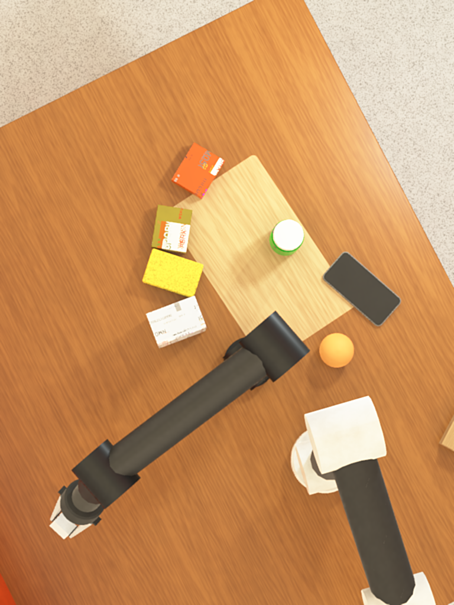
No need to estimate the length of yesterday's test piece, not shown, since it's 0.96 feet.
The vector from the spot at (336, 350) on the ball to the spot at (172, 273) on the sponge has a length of 1.2 feet.
